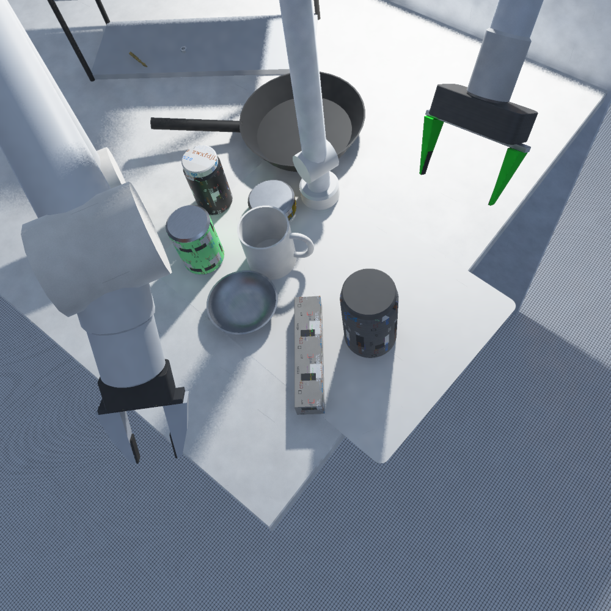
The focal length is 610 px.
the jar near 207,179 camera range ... 1.037 m
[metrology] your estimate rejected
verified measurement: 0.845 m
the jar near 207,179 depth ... 0.845 m
